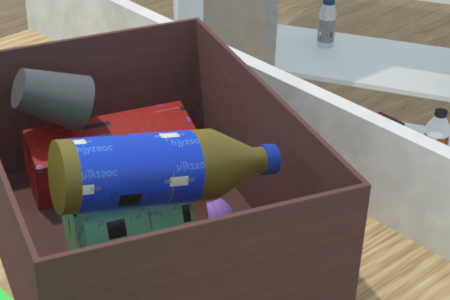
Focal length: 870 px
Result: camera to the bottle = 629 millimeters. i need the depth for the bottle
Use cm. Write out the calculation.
Depth = 62.9 cm (as stated)
There's nothing to calculate: the depth is 62.9 cm.
